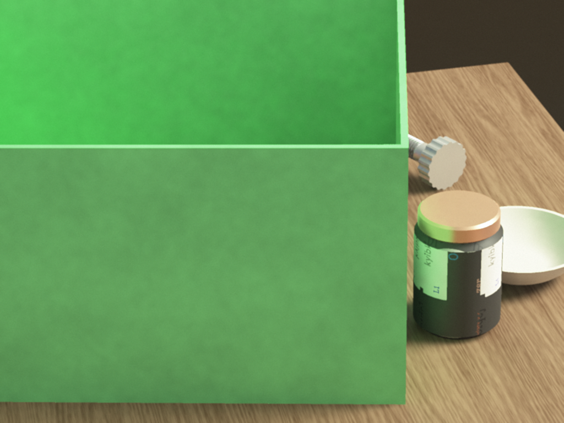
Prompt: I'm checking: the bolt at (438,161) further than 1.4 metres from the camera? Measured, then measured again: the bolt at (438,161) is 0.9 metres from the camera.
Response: nope

